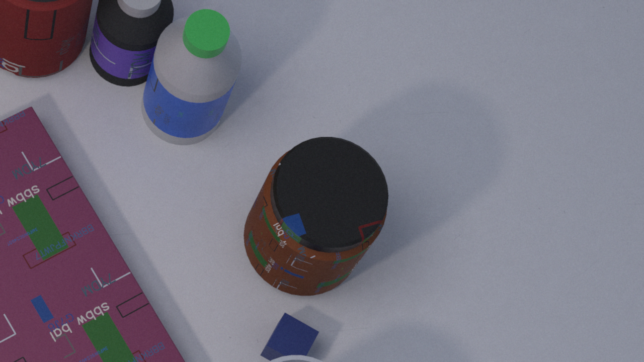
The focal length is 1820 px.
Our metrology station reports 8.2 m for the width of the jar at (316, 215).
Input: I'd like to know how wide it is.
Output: 8.2 m can't be right. It looks like about 8.2 centimetres.
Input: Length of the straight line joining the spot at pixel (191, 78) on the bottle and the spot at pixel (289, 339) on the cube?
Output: About 19.3 centimetres
